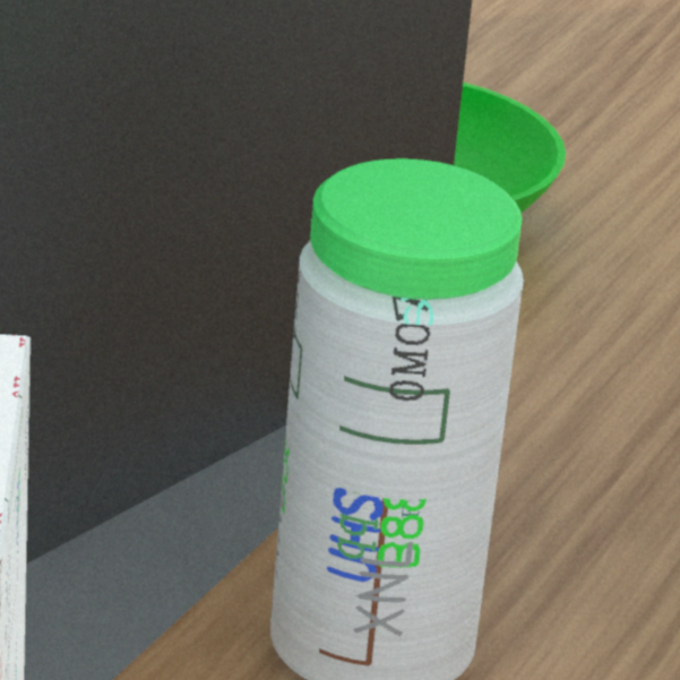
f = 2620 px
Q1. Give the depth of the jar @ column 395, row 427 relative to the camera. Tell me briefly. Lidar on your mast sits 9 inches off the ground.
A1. The range from the camera to the jar @ column 395, row 427 is 27 inches.

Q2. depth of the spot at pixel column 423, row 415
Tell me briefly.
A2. The spot at pixel column 423, row 415 sits 27 inches from the camera.

